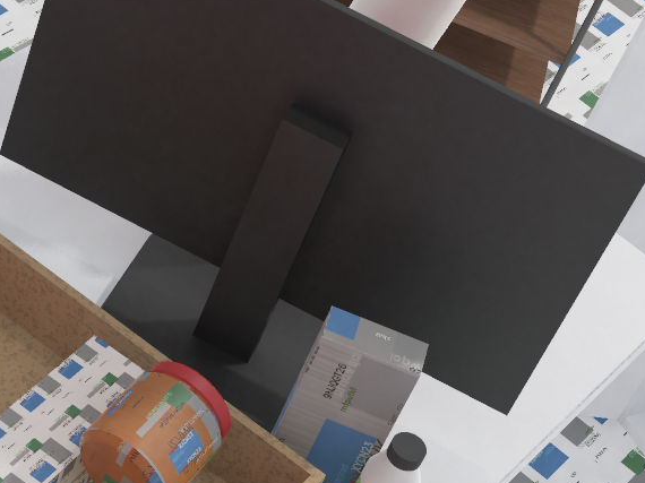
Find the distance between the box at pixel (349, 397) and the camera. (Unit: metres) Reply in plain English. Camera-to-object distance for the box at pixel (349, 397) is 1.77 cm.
That 1.77 cm doesn't fit this picture. I'd estimate 1.77 m.
